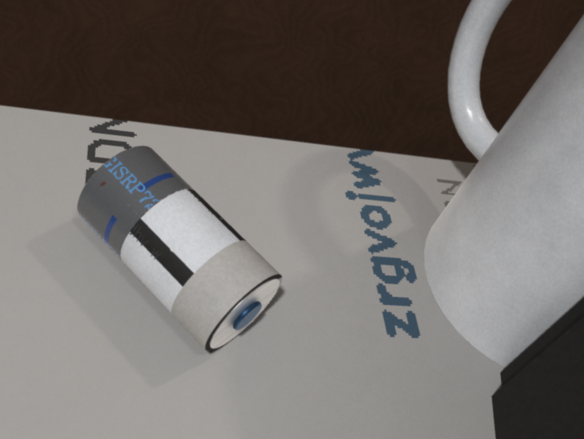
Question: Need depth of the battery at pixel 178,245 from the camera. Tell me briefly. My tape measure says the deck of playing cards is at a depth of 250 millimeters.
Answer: The distance from the camera to the battery at pixel 178,245 is 171 millimeters.

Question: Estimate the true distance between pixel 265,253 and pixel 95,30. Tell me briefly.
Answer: Taking depth into account, pixel 265,253 and pixel 95,30 are 319 millimeters apart.

